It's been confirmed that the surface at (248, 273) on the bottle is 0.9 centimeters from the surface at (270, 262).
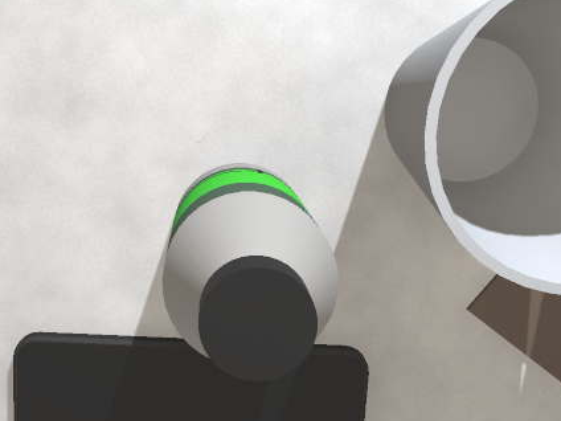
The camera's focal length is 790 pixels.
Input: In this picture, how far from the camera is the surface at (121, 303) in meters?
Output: 0.324
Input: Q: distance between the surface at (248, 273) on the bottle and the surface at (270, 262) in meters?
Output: 0.009
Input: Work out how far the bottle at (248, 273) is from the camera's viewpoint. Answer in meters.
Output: 0.198
